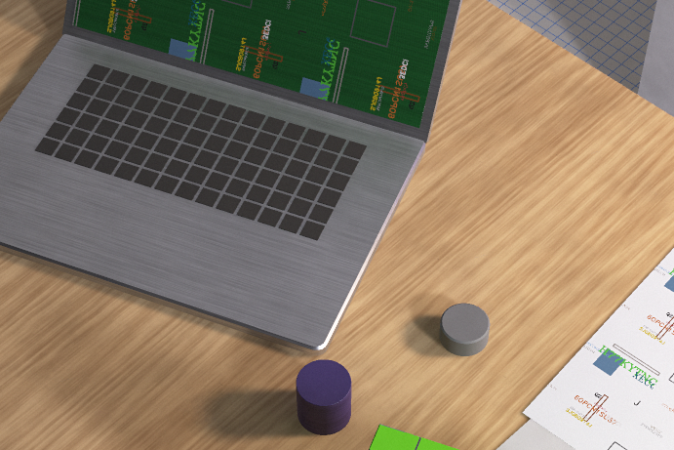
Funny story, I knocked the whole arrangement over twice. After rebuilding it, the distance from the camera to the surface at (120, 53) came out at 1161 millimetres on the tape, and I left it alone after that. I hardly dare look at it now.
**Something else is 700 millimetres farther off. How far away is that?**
1861 millimetres

